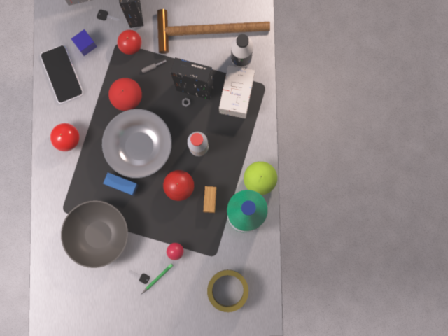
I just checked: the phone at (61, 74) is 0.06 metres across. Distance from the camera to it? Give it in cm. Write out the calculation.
True size = 6.0 cm, as given
Edge pixels: (49, 79), (74, 69)
Size in the image = √((74 - 49)² + (79 - 69)²) = 27 px
Focal length ≈ 680 px
Distance = focal length · true size / size in the image = 680 · 6.0 / 27 = 151.1 cm
